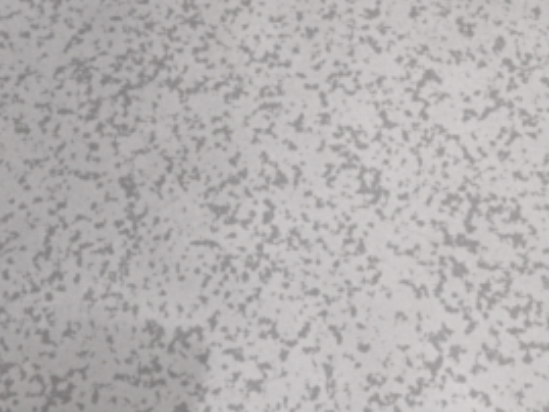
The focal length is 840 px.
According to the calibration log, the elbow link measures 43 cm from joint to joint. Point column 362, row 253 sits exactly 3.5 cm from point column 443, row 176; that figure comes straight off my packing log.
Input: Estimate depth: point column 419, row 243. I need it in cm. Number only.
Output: 24.6
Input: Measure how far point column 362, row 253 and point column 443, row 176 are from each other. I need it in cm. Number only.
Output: 3.5
